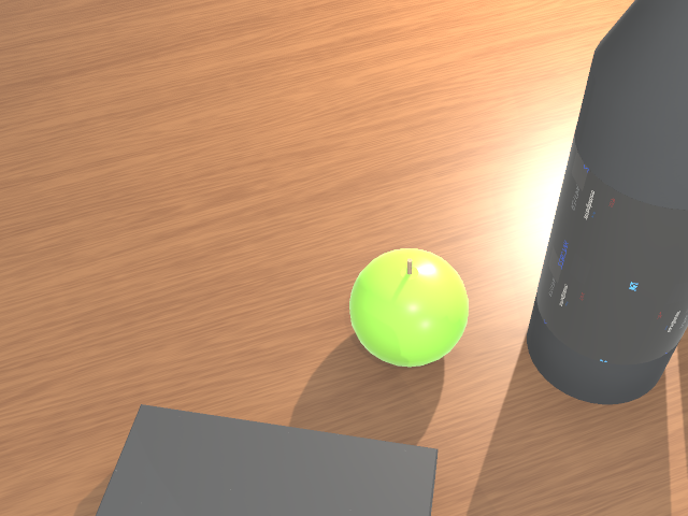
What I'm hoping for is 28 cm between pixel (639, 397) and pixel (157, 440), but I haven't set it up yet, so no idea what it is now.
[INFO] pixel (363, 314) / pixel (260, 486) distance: 10.1 cm
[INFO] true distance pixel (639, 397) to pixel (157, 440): 25.3 cm
